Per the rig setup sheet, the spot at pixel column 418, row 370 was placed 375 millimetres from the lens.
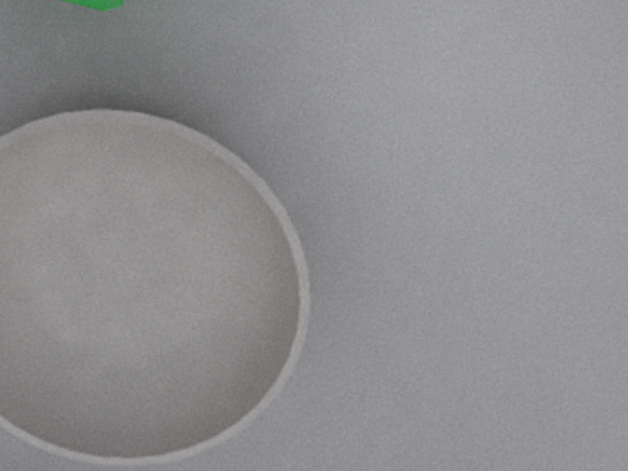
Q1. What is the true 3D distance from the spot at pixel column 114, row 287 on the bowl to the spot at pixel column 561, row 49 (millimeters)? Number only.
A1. 218

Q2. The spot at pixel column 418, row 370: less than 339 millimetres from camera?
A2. No

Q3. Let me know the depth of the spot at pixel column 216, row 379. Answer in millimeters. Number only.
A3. 344

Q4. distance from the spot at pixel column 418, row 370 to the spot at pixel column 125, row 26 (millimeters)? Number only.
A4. 208

